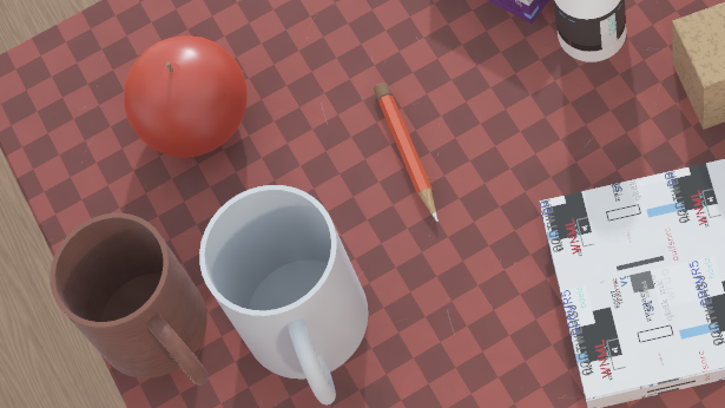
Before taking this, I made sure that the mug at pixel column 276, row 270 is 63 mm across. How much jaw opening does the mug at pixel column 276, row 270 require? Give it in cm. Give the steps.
Real size ≈ 6.3 cm (as stated)
There's nothing to calculate: the width is 6.3 cm.
